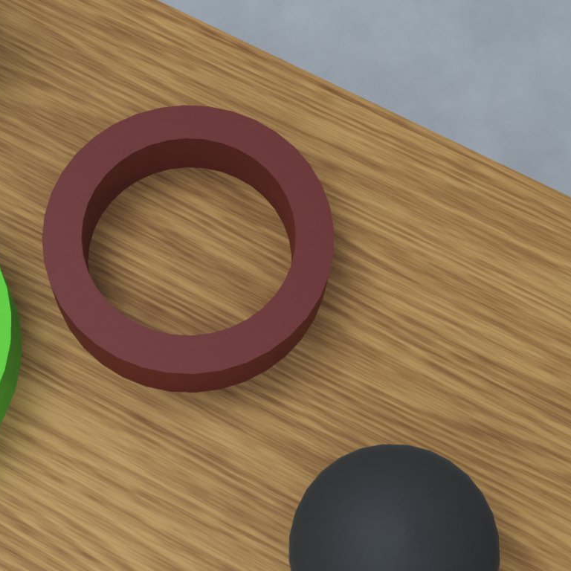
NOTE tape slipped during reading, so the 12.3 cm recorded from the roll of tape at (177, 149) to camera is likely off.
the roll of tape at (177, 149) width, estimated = 10.3 cm.
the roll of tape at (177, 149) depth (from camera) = 44 cm.
